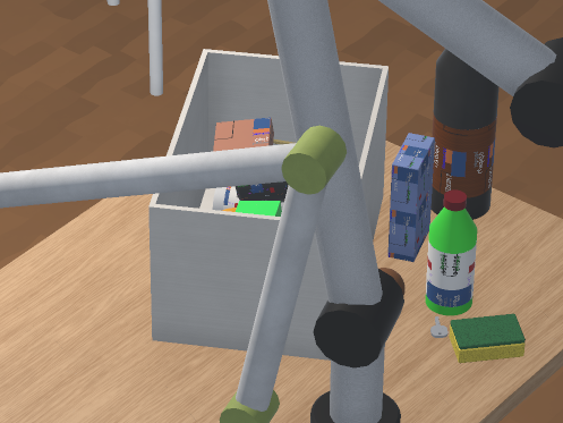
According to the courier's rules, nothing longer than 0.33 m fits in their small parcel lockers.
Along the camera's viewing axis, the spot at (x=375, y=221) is 3.66 m out.
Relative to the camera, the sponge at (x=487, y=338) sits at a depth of 3.43 m.
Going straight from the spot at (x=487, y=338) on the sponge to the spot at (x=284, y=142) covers 0.41 m.
